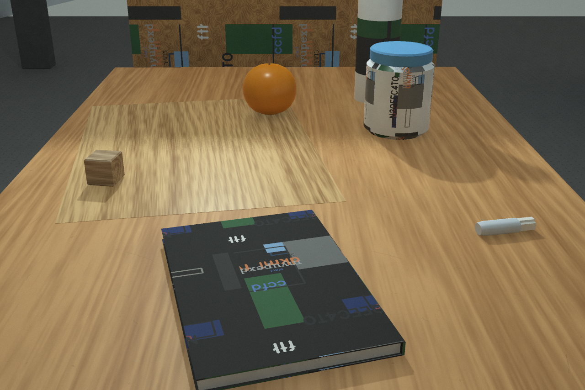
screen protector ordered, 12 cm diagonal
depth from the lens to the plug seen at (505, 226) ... 58 cm
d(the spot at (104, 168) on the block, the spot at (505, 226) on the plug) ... 39 cm
